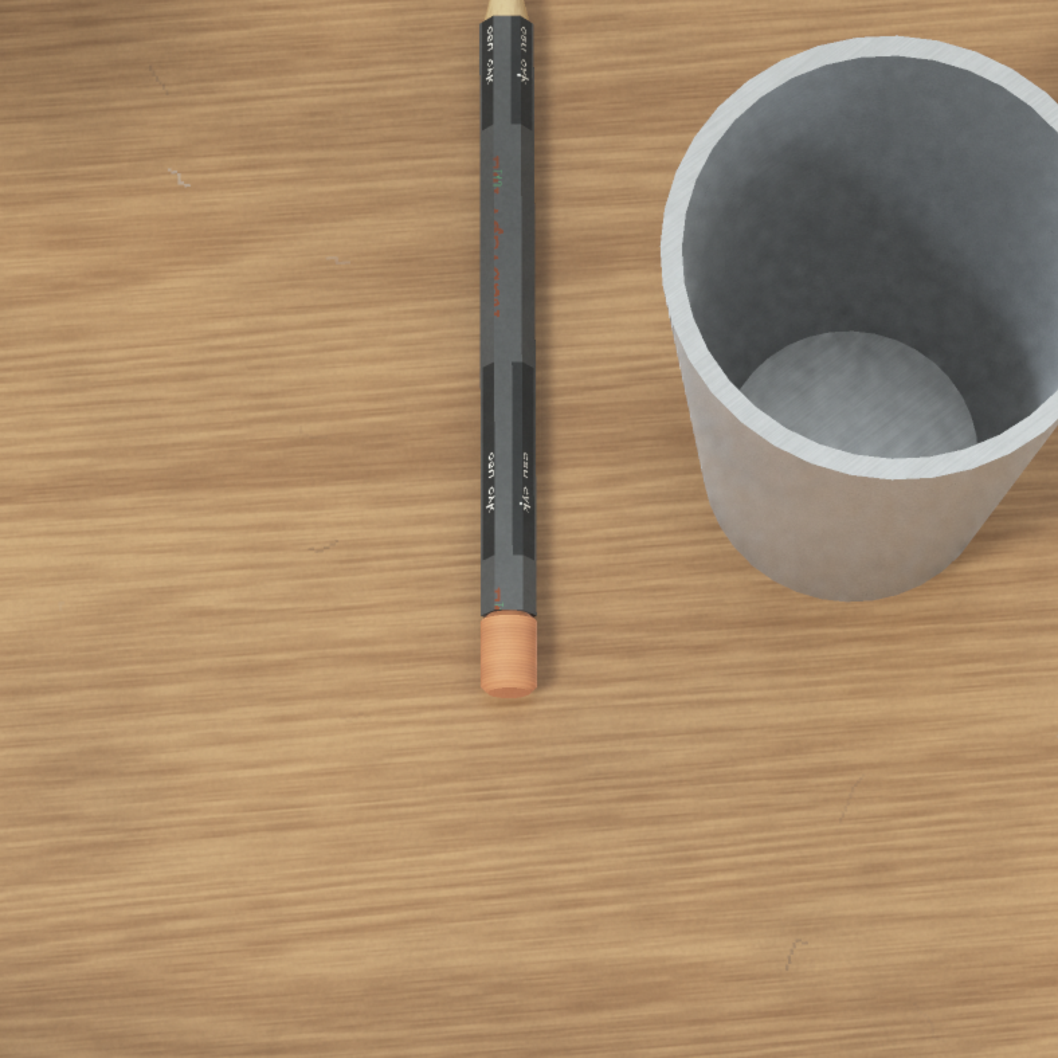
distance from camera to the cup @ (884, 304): 892 millimeters.
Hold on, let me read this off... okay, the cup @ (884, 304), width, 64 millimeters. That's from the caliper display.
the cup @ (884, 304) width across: 64 millimeters.
